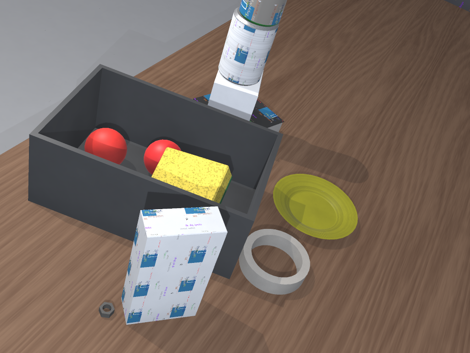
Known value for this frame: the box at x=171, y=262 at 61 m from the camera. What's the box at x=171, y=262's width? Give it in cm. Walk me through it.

61 m can't be right, so I'll go by the picture.
Depth ≈ 61.2 cm
Edge pixels: (130, 256), (211, 274)
Span in the image = √((211 - 130)² + (274 - 256)²) = 83 px
Focal length ≈ 540 px
True span = depth · span in the image / focal length = 61.2 · 83 / 540 = 9.4 cm
